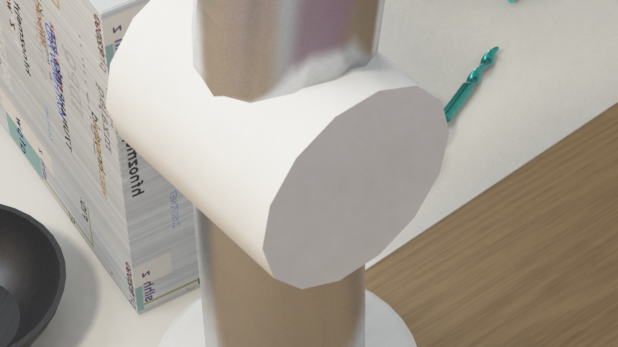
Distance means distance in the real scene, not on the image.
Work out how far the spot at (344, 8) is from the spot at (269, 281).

In the real scene, the spot at (344, 8) and the spot at (269, 281) are separated by 14.7cm, point to point.

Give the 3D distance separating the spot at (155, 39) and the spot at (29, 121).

The spot at (155, 39) and the spot at (29, 121) are 26.3cm apart.

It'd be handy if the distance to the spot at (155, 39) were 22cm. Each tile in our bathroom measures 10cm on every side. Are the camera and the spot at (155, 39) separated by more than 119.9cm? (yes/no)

No.

